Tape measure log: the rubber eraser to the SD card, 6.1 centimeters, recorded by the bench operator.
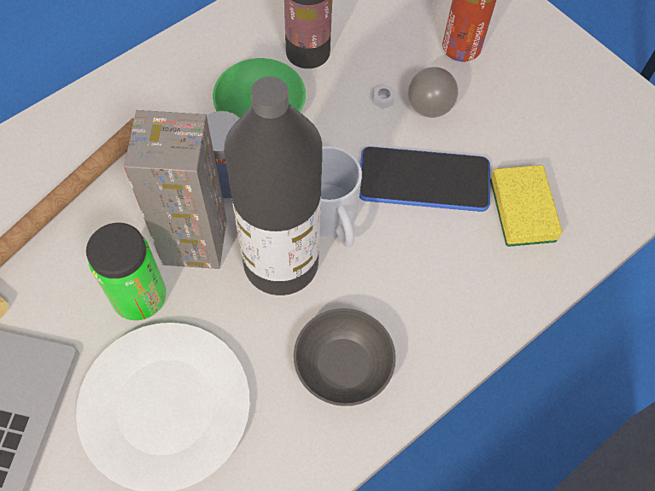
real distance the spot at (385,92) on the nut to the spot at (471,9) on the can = 14.6 centimeters.
